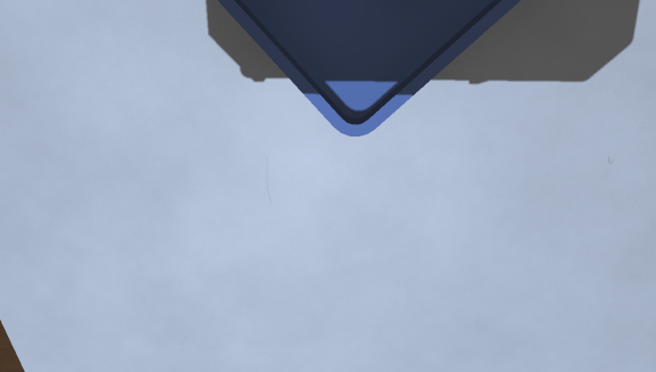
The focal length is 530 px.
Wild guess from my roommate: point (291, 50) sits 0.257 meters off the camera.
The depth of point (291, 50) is 0.27 meters.
